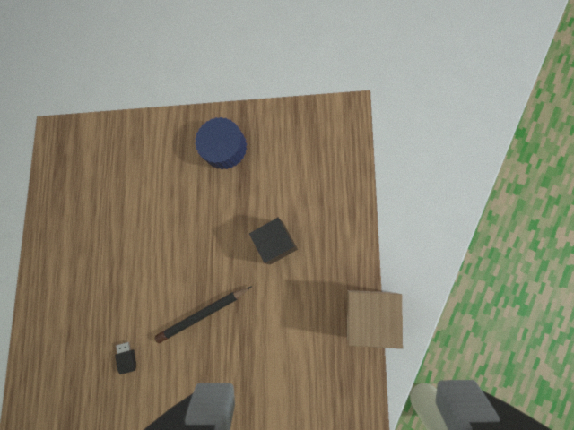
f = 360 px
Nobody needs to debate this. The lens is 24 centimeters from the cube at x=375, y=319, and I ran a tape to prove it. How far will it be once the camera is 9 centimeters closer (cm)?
15 centimeters

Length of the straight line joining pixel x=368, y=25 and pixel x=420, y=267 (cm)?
21.2 centimeters

